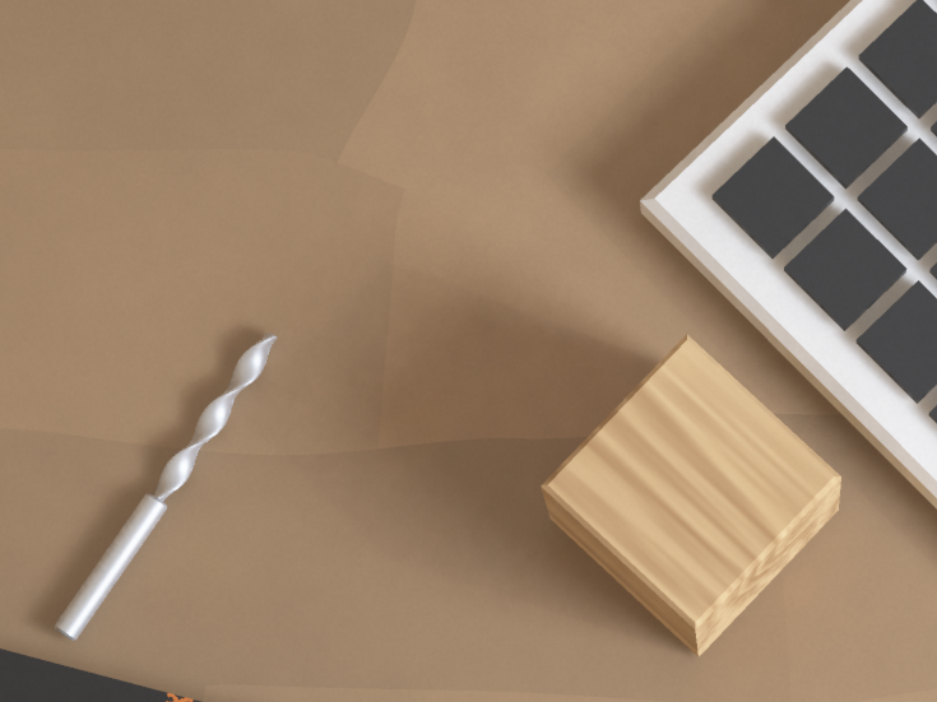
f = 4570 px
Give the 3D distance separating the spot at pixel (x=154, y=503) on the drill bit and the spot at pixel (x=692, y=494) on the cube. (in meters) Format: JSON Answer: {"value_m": 0.106}
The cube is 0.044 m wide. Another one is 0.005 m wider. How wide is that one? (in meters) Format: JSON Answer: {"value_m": 0.049}
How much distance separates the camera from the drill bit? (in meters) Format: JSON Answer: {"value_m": 0.853}
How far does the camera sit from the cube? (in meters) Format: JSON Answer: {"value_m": 0.819}
